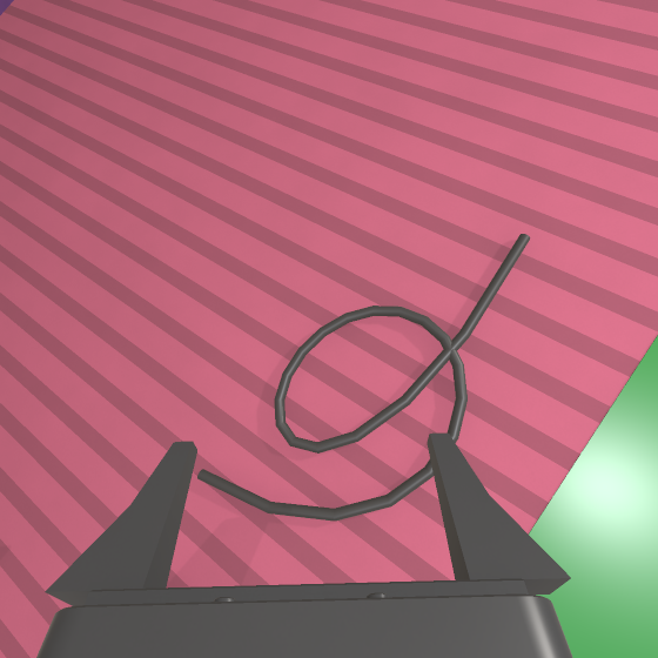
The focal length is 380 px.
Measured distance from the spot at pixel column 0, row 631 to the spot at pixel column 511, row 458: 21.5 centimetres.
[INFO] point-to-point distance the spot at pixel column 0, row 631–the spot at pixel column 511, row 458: 21.5 centimetres
